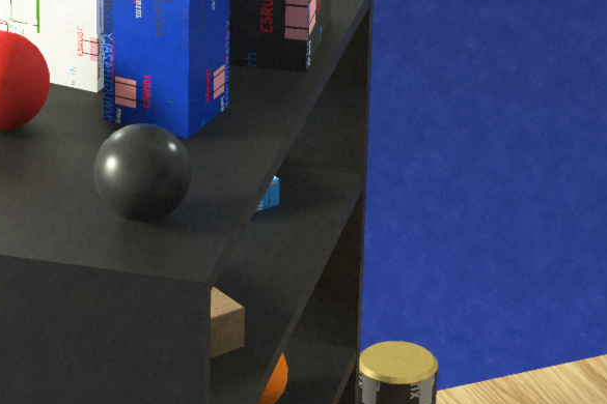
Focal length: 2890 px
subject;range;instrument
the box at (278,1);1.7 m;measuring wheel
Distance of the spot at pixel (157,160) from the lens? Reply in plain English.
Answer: That's 1.5 m.
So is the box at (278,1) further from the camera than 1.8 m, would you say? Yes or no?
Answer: No.
